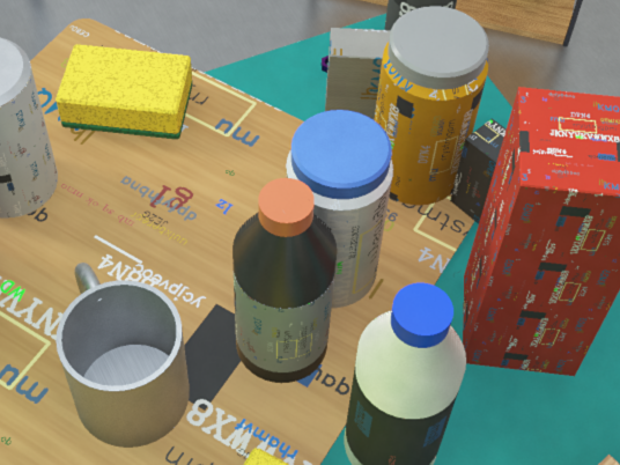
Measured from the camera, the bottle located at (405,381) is 538mm away.
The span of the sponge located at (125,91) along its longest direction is 95mm.
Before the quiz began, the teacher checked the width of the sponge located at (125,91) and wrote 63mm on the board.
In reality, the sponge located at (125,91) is 63mm wide.
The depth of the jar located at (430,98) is 657mm.
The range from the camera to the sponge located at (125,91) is 773mm.
